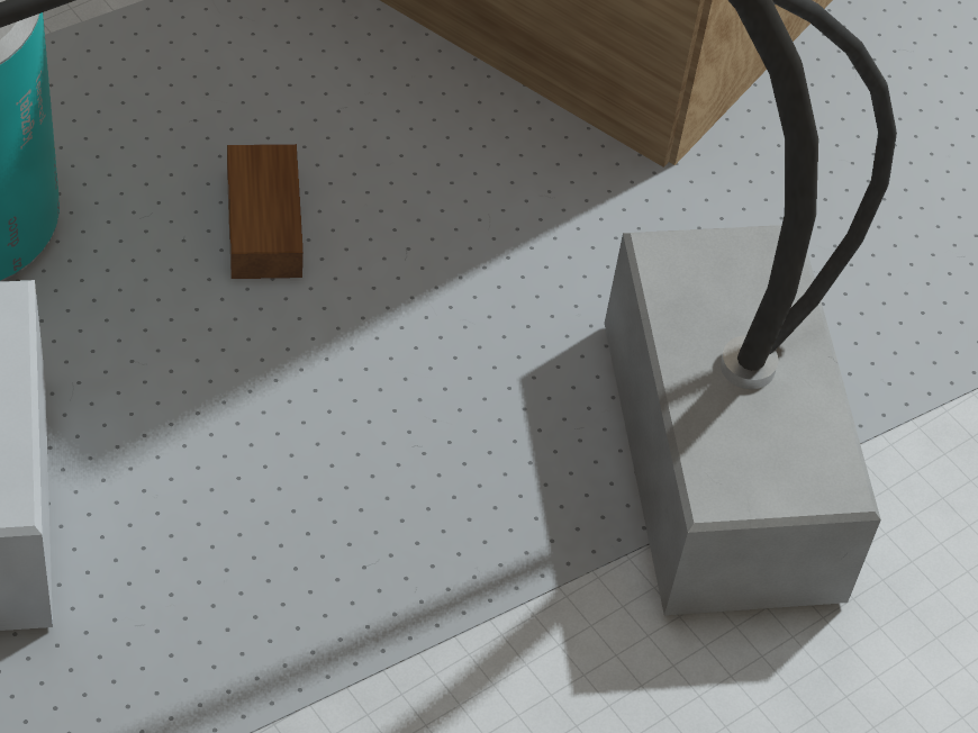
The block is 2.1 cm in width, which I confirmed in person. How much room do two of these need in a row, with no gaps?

That comes to 4.2 cm.

